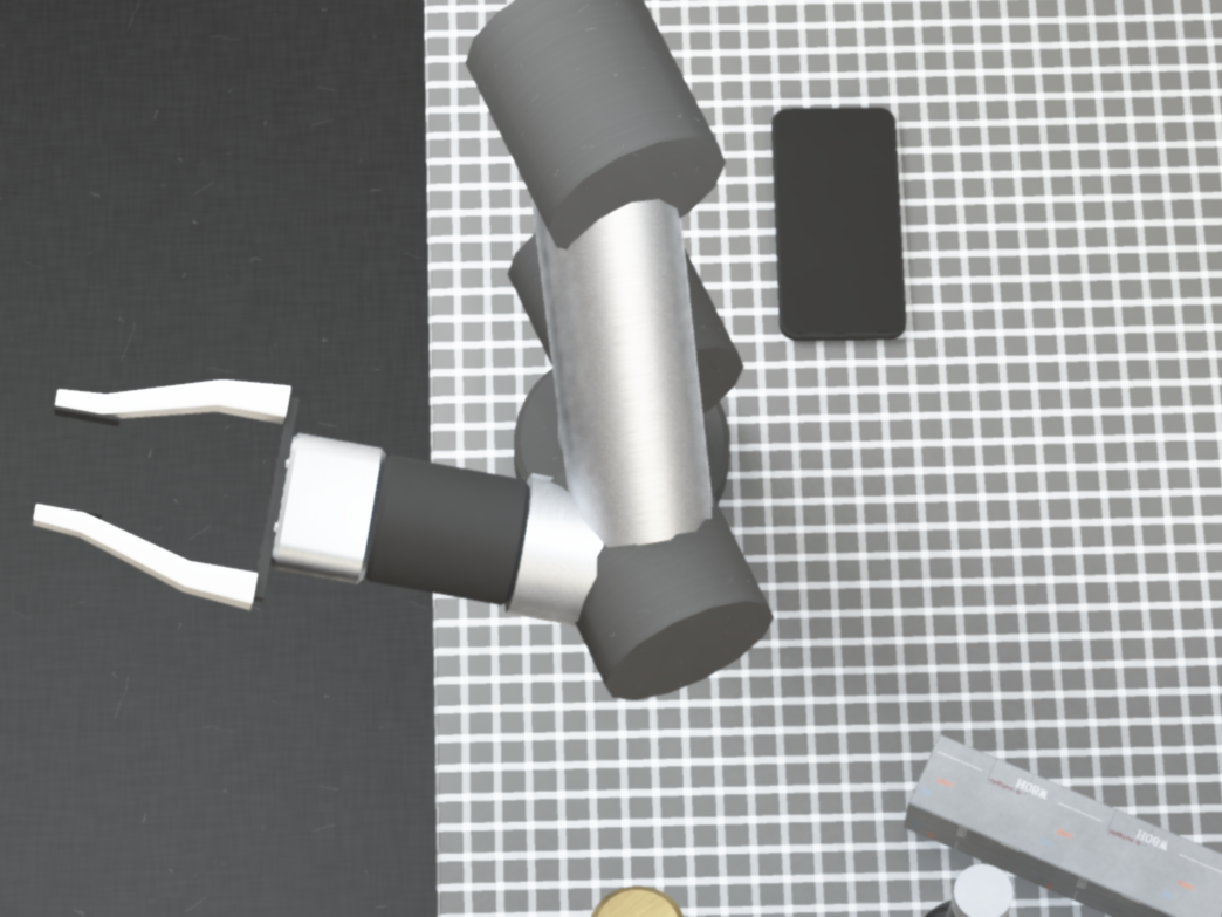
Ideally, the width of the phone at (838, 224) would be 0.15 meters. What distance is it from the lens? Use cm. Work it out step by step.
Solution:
Real size ≈ 7.6 cm
Edge pixels: (775, 226), (900, 221)
Size in pixels = √((900 - 775)² + (226 - 221)²) = 125 px
Focal length ≈ 4350 px
Distance = focal length · real size / size in pixels = 4350 · 7.6 / 125 = 264.5 cm
